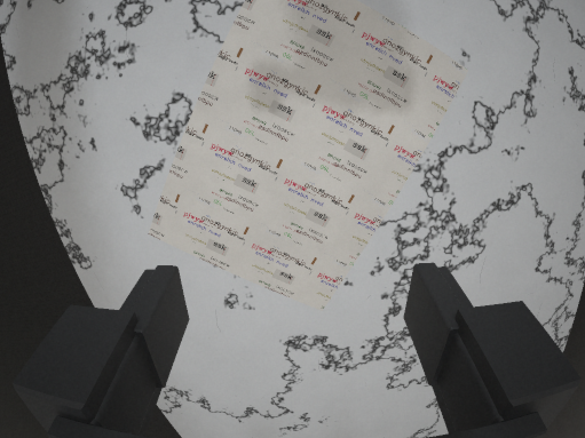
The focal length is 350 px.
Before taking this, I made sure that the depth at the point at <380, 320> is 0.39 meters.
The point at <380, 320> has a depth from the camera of 0.39 meters.
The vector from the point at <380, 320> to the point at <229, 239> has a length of 0.2 meters.
